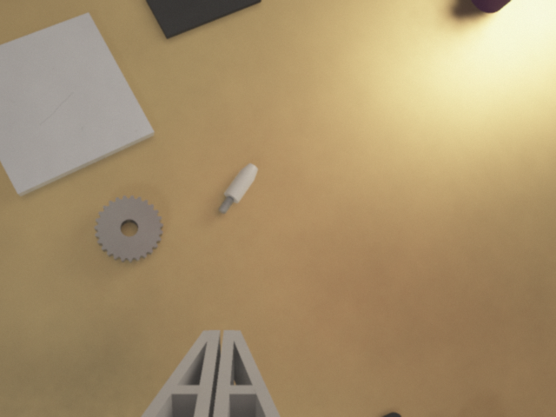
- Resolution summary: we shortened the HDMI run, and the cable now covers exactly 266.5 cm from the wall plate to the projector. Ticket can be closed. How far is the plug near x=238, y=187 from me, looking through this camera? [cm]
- 32.4 cm or so.
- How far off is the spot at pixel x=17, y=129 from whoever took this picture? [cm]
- Looks like 30 cm.
